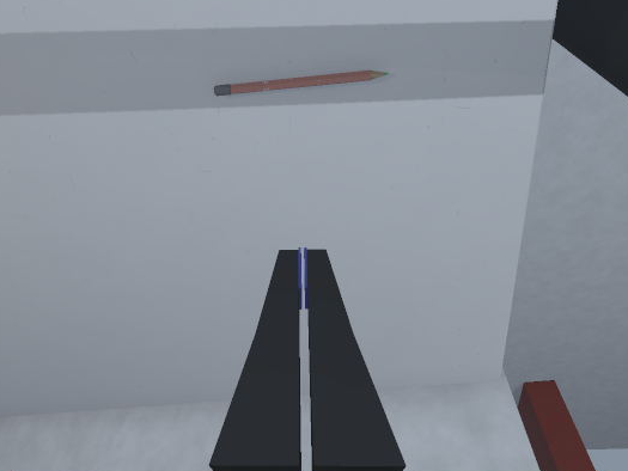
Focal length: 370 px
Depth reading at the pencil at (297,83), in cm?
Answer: roughly 28.6 cm
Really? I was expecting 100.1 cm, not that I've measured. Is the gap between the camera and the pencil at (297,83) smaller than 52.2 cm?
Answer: yes
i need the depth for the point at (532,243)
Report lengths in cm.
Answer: roughly 173 cm
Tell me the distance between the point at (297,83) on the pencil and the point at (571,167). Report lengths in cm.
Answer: roughly 150.4 cm
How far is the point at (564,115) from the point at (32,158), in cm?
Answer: roughly 148.3 cm
